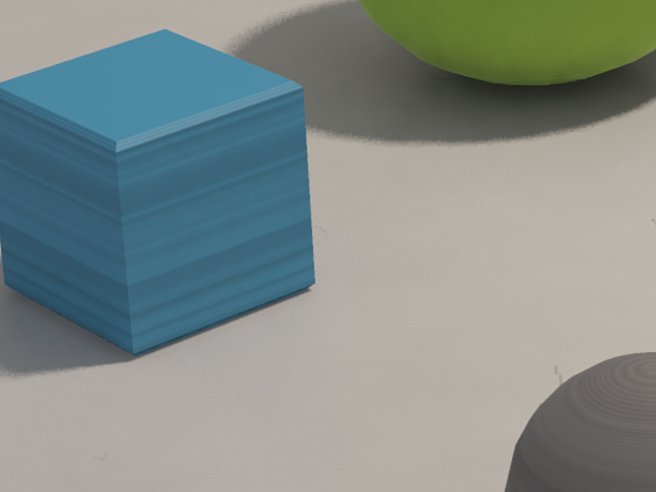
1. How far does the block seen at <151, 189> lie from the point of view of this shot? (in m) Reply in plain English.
That's 0.532 metres.
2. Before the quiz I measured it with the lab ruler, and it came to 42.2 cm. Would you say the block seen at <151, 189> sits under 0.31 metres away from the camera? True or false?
false
